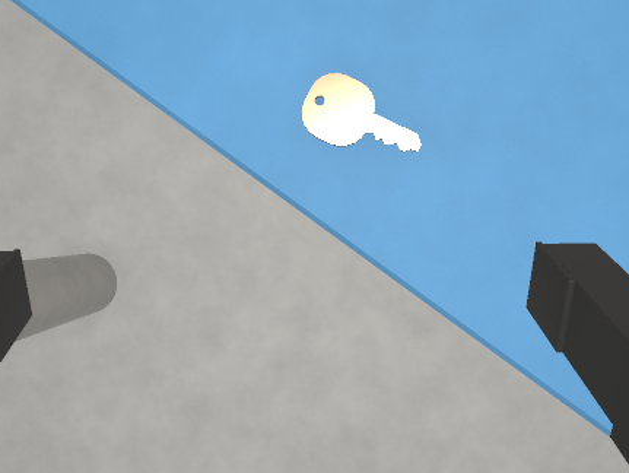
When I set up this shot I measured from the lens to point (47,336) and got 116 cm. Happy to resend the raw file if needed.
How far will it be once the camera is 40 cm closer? 76 cm.
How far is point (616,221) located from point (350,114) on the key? 12.9 cm.
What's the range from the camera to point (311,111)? 29.2 cm.
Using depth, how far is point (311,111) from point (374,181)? 4.3 cm.
